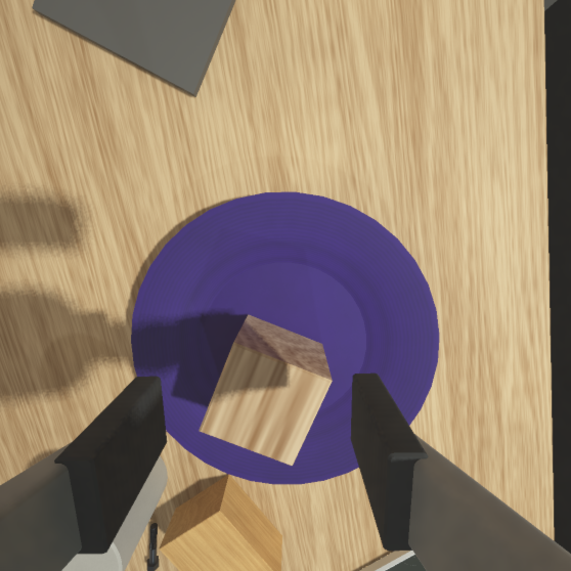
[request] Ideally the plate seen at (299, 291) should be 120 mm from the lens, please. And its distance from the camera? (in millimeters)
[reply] Roughly 183 mm.
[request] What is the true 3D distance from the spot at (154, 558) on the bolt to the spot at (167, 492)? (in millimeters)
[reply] Roughly 49 mm.
